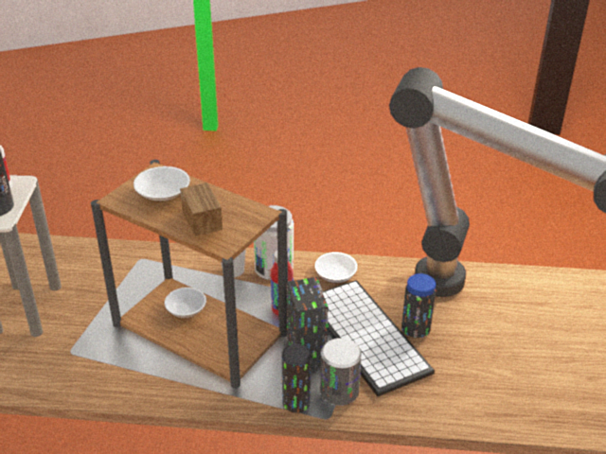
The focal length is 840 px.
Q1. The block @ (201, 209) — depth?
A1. Depth: 1.46 metres.

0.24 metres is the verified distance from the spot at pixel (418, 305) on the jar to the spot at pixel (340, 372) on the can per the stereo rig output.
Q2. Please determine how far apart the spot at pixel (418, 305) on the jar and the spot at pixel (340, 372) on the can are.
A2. You said it's 0.24 metres.

